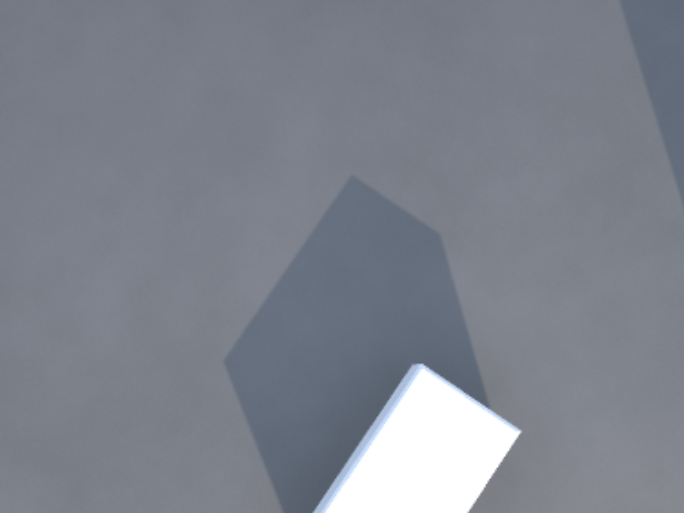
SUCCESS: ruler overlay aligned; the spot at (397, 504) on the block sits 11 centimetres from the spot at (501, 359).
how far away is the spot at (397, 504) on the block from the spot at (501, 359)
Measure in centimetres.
11 centimetres
